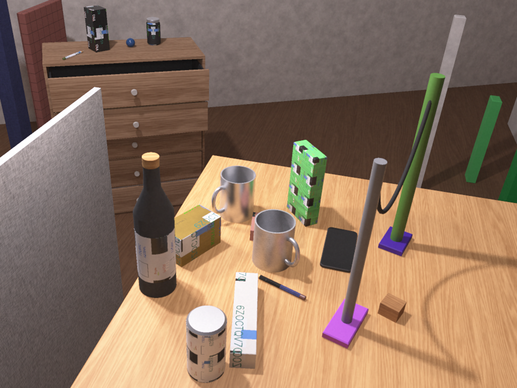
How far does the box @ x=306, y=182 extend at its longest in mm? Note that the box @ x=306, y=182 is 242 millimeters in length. 242 millimeters.
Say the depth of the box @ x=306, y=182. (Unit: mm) 1508 millimeters.
